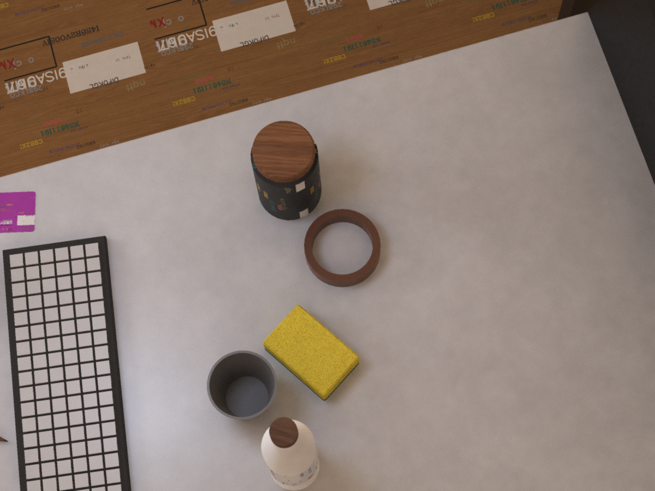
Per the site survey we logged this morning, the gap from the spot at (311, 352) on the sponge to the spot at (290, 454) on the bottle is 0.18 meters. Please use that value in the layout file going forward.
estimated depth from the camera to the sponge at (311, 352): 1.51 meters
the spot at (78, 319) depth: 1.54 meters
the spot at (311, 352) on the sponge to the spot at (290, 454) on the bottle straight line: 0.18 meters
